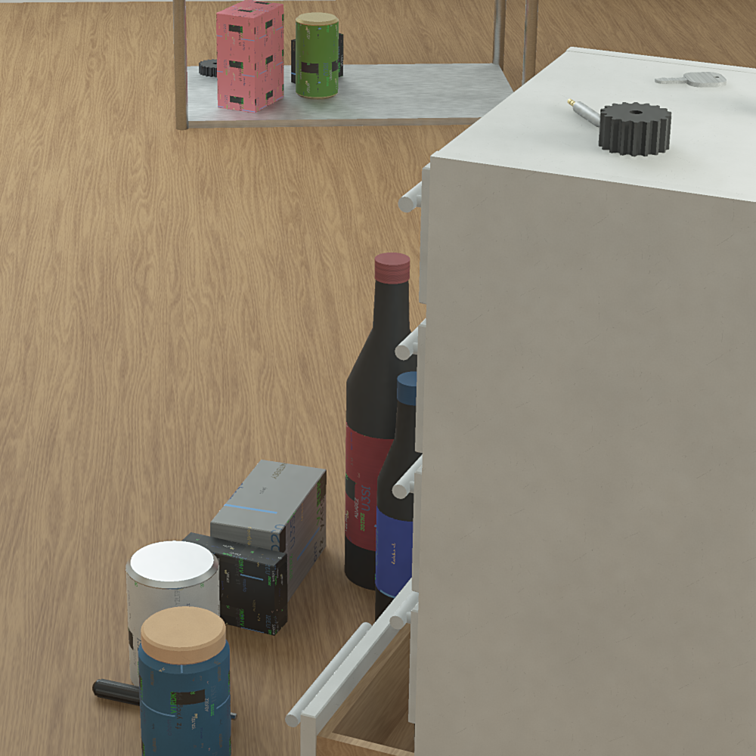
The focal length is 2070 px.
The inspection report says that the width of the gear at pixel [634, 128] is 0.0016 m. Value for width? That 0.0016 m doesn't fit this picture. I'd estimate 0.04 m.
